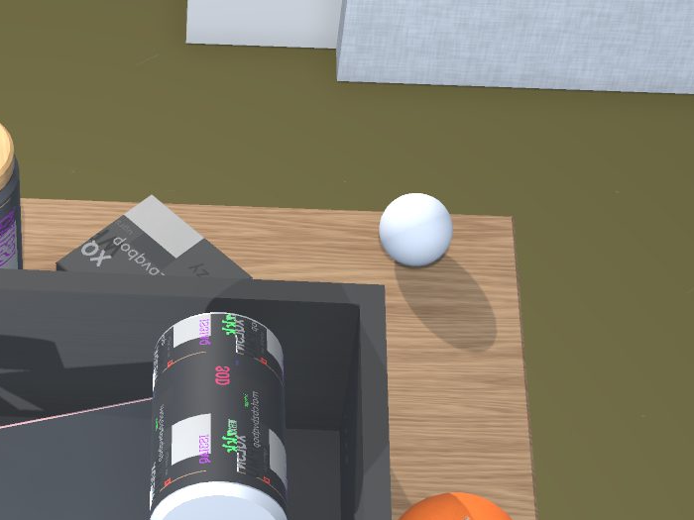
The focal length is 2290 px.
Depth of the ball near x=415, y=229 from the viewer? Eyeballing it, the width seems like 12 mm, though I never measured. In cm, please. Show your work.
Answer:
Real size: about 4.2 cm
Edges: (390, 255), (441, 204)
Size in pixels = sqrt((441 - 390)^2 + (255 - 204)^2) = 72 px
Depth = focal length * real size / size in pixels = 2290 * 4.2 / 72 = 133.6 cm
